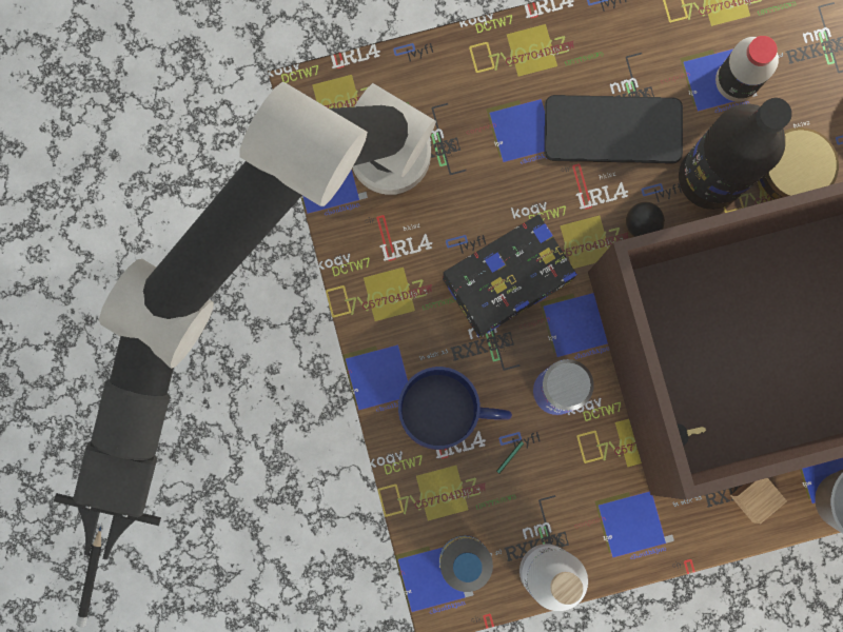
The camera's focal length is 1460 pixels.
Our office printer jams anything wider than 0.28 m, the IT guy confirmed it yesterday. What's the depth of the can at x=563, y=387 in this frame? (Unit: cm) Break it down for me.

Physical size ≈ 5.0 cm
Endpoints: (552, 365), (574, 409)
Apparent size = √((574 - 552)² + (409 - 365)²) = 49 px
Depth = focal length · physical size / apparent size = 1460 · 5.0 / 49 = 149.0 cm
